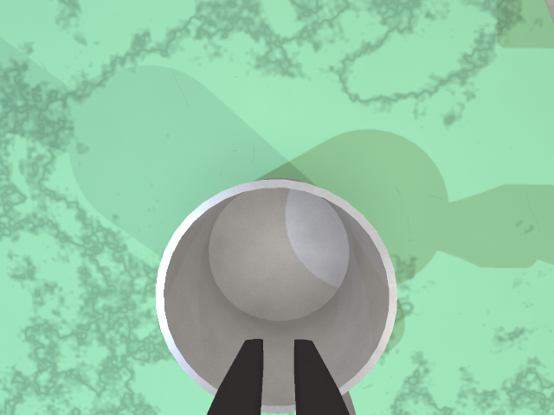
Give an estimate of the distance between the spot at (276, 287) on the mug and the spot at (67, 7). About 20.4cm
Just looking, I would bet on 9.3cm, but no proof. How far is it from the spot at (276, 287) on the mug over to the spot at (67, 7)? About 20.4cm
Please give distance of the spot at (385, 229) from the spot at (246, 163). About 9.3cm
